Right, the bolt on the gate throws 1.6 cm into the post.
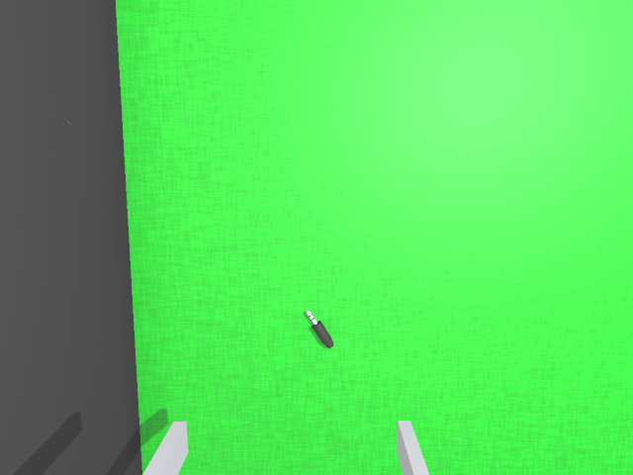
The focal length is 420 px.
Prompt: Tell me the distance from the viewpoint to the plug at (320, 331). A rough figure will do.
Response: ~36 cm

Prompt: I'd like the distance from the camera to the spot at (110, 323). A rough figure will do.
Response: ~32 cm

